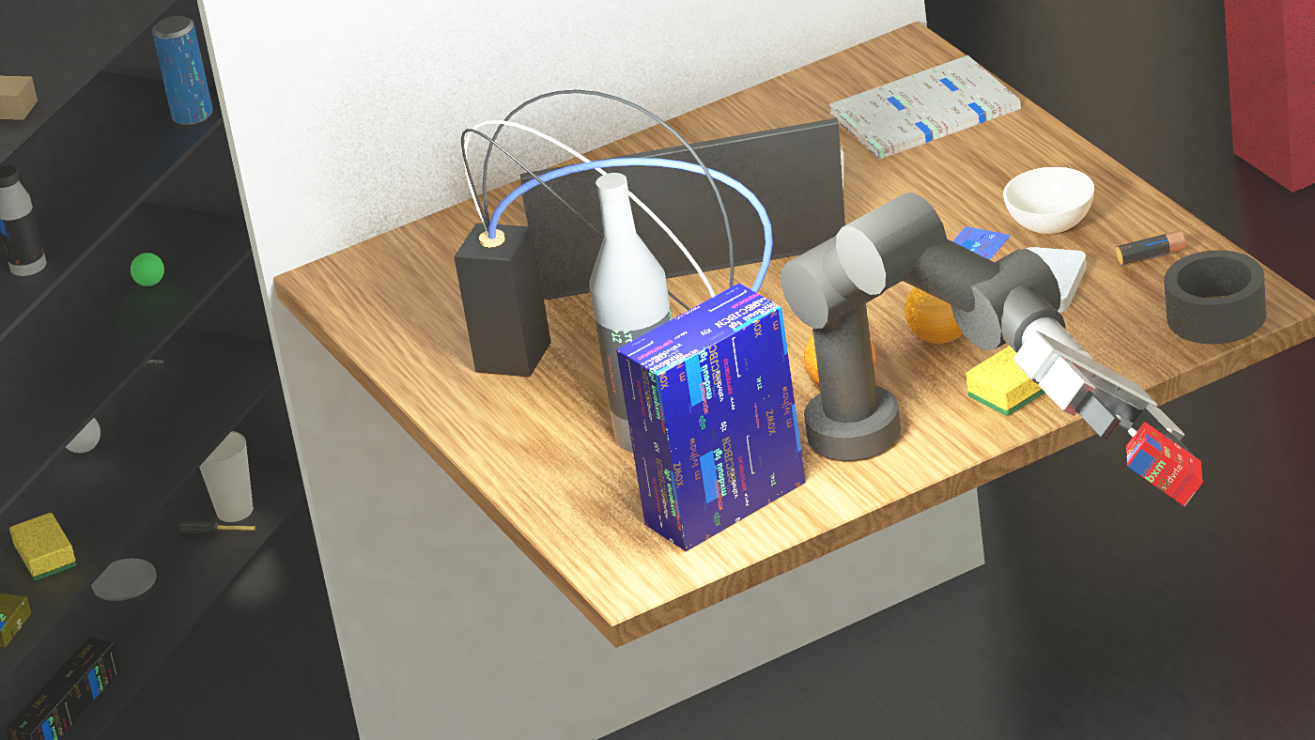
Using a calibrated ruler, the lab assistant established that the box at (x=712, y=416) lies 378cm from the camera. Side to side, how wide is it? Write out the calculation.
Depth ≈ 378.0 cm, as given
Endpoints: (629, 431), (794, 403)
Size in the image = √((794 - 629)² + (431 - 403)²) = 167 px
Focal length ≈ 4100 px
Real size = depth · size in the image / focal length = 378.0 · 167 / 4100 = 15.4 cm
